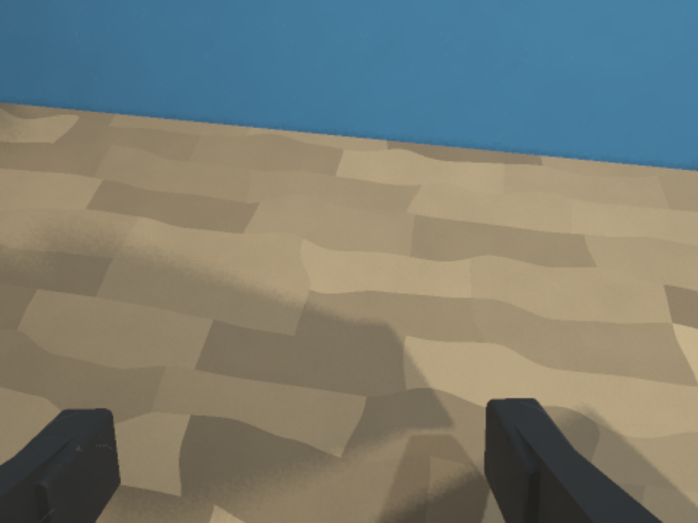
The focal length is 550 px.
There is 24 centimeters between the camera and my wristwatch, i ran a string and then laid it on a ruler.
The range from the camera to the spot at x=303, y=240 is 18 centimeters.
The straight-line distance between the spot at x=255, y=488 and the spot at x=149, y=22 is 53 centimeters.
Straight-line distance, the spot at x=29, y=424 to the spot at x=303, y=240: 9 centimeters.
